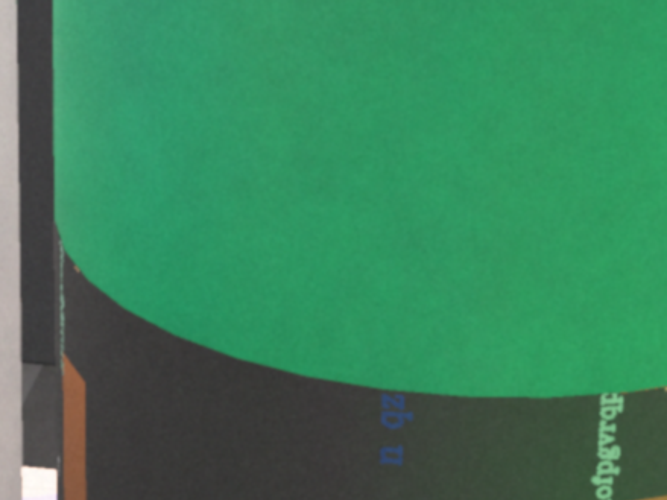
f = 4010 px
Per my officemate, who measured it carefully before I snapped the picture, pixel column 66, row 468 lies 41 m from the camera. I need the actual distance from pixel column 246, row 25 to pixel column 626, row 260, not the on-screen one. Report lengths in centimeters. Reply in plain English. Straight line: 4.1cm.
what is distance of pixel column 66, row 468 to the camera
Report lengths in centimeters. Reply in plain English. Roughly 41.1cm. The 41 m figure must have the wrong number or unit.
